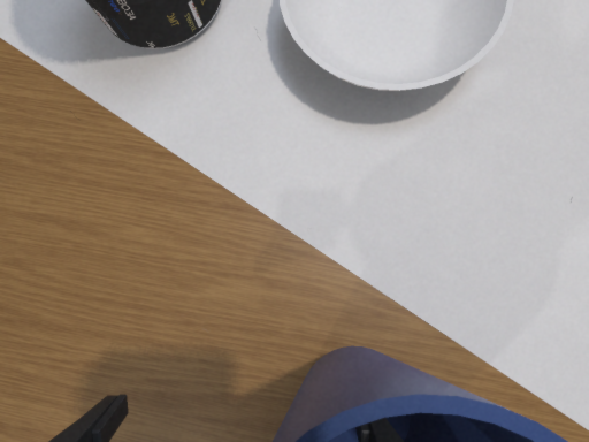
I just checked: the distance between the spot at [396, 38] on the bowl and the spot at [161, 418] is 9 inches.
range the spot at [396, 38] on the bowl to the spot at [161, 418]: 9 inches.
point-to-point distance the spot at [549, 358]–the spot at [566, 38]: 6.6 inches.
